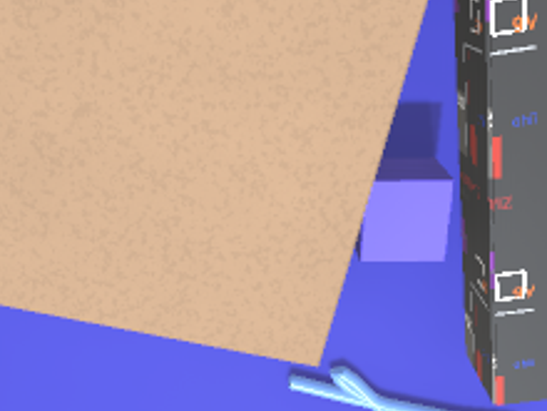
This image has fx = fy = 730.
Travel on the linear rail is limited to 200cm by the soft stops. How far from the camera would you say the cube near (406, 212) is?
23.5cm

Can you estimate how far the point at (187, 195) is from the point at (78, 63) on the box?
4.6cm

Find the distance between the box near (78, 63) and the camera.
19.4cm

